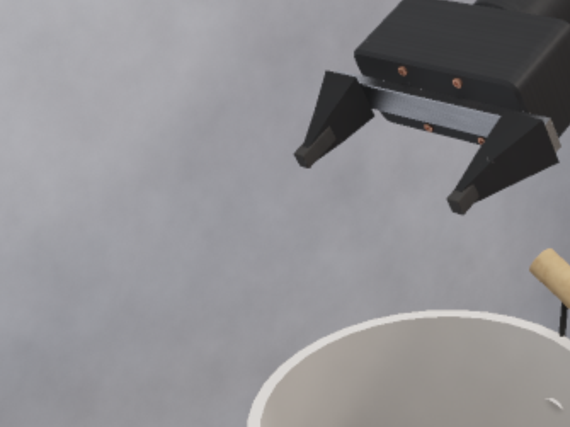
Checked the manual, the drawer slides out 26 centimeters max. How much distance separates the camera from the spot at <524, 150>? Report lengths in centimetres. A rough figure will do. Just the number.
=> 59
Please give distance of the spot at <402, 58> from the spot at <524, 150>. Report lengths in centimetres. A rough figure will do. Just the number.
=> 8
